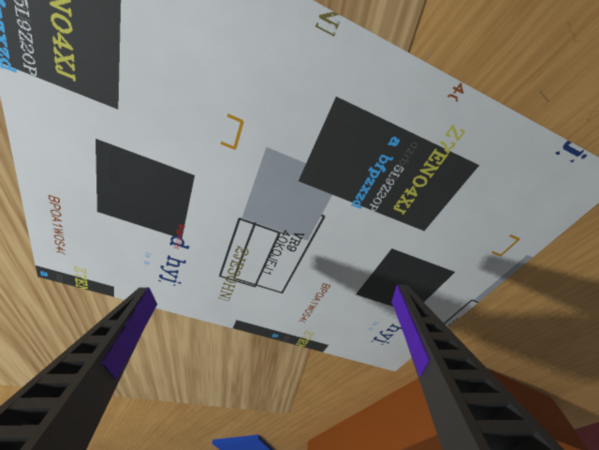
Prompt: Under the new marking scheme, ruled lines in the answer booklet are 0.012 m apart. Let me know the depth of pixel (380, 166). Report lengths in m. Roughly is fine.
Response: Approx. 0.13 m

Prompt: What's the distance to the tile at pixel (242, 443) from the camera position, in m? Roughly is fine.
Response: Approx. 0.34 m

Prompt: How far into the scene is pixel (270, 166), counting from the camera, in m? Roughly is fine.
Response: Approx. 0.13 m

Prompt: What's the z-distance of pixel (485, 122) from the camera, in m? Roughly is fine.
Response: Approx. 0.12 m

